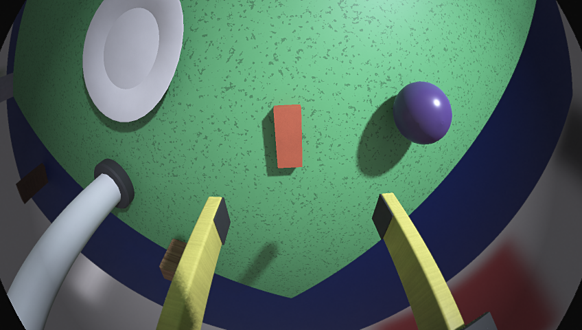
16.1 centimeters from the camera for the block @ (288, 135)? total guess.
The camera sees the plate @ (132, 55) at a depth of 15 centimeters.
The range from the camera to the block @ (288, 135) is 19.6 centimeters.
